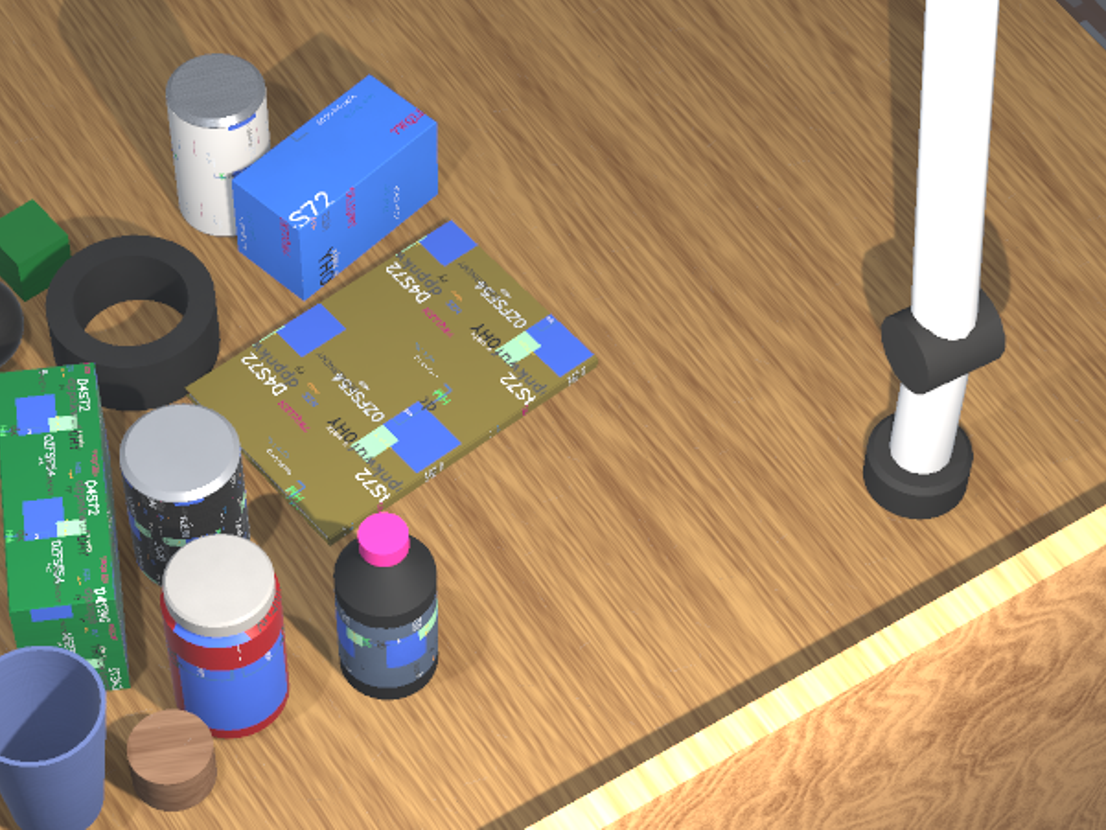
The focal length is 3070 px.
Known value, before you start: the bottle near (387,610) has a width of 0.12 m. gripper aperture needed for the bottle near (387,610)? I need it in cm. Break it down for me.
Actual span = 12.0 cm, as given
So the width is 12.0 cm.
